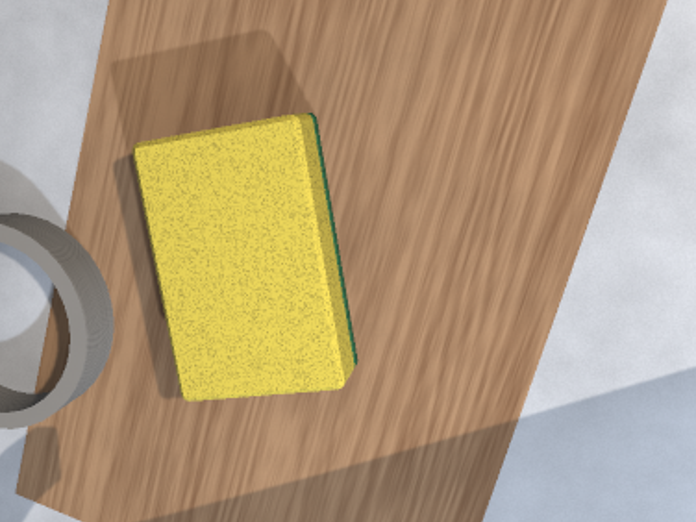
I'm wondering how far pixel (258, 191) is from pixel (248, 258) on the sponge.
2.5 cm
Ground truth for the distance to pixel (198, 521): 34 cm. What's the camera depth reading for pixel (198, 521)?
34 cm
